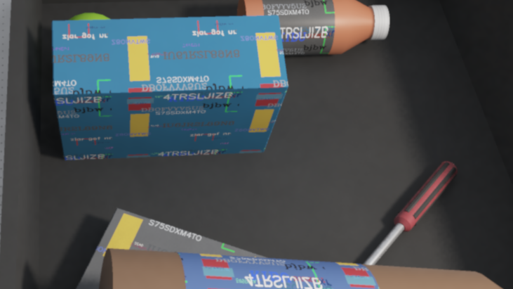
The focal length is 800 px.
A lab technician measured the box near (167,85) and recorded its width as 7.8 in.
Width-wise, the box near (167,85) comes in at 7.8 in.
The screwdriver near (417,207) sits 29.4 in from the camera.
